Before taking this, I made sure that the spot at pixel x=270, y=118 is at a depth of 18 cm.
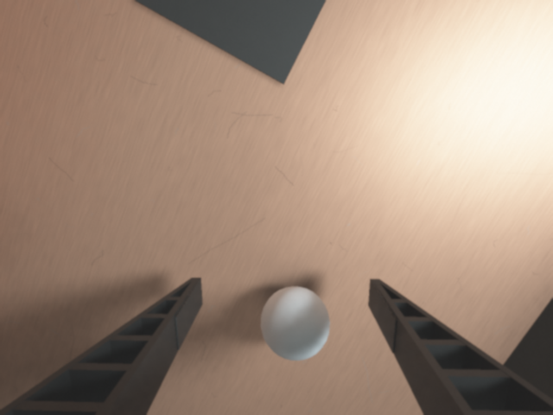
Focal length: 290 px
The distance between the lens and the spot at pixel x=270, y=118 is 18 cm.
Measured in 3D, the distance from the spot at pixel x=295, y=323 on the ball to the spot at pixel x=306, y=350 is 1.7 cm.
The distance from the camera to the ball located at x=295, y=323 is 16.2 cm.
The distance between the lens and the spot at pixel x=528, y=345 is 29.8 cm.
